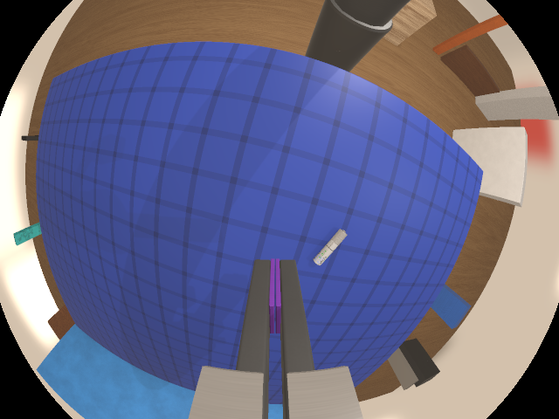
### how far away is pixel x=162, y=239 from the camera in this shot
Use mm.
Roughly 181 millimeters from the viewpoint.

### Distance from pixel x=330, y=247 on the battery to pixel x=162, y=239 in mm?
Somewhere around 189 millimeters.

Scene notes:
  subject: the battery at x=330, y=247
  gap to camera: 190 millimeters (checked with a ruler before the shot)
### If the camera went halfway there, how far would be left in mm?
That comes to 95 millimeters.

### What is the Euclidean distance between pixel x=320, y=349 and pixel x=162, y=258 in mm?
It comes to 296 millimeters.

